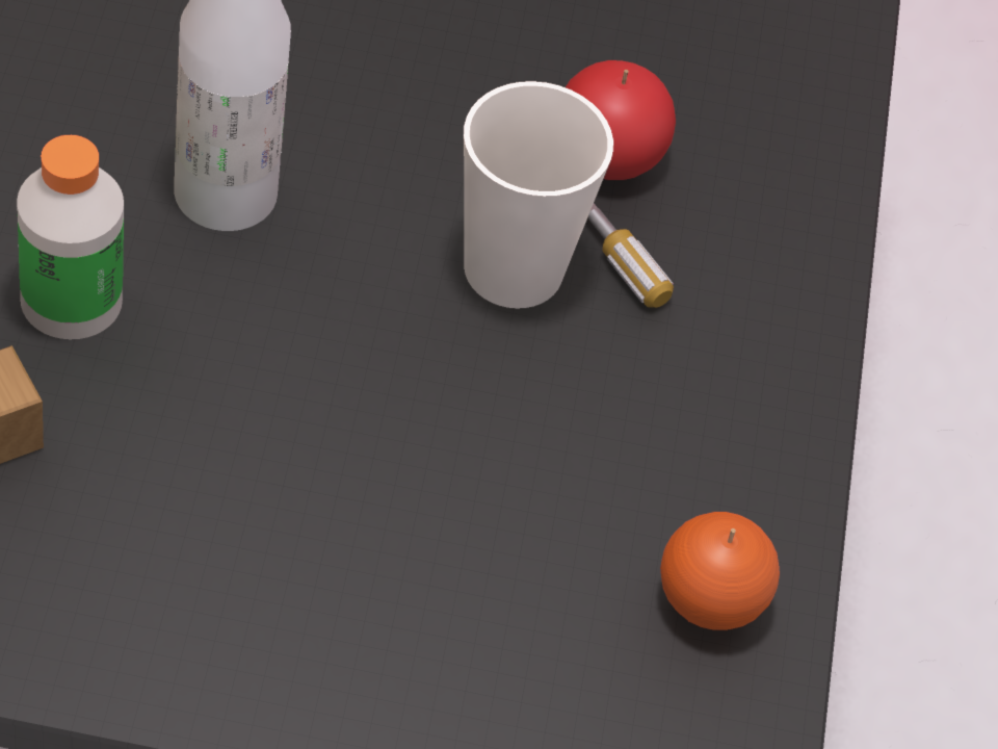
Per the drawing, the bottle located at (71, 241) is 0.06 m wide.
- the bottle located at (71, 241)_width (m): 0.06
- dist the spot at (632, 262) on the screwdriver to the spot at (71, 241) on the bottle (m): 0.35
